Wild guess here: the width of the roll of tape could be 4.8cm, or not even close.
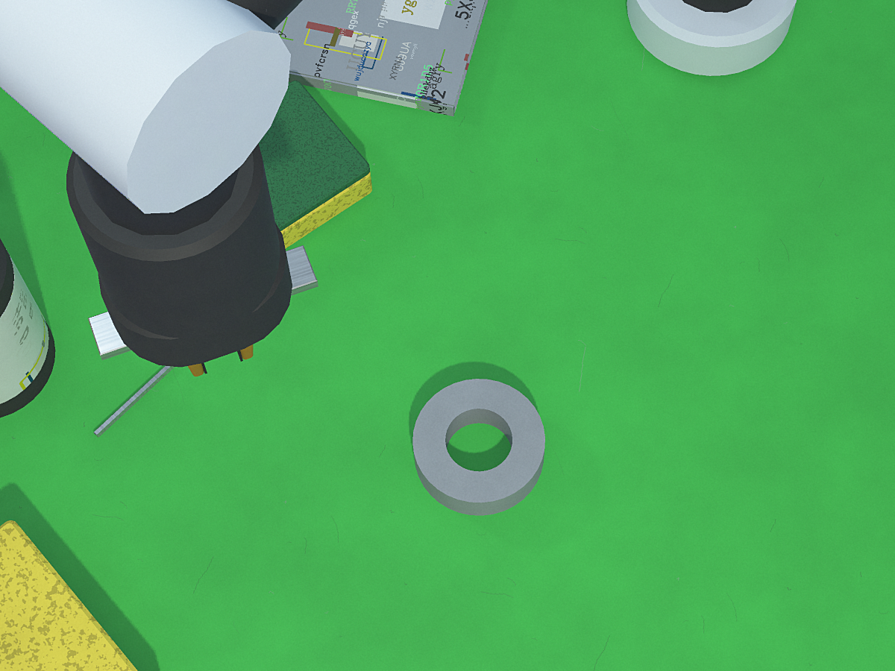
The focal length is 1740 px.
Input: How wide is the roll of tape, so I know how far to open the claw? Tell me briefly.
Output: Around 6.2cm across.
